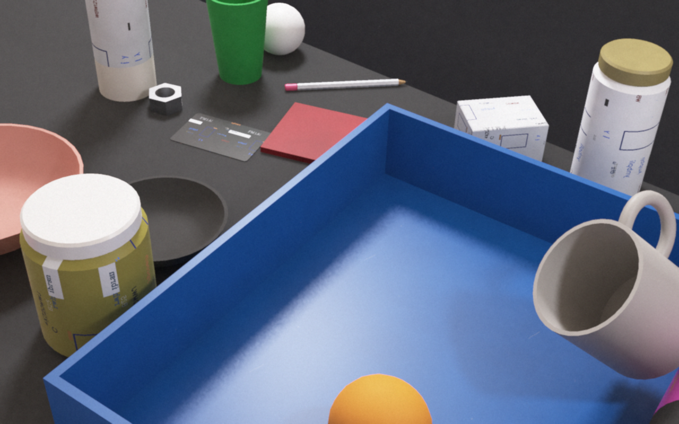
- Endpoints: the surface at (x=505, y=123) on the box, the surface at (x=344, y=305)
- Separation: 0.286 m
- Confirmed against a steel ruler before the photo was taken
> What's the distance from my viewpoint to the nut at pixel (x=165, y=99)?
Around 1.081 m
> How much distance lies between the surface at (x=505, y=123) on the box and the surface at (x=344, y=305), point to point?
0.286 m
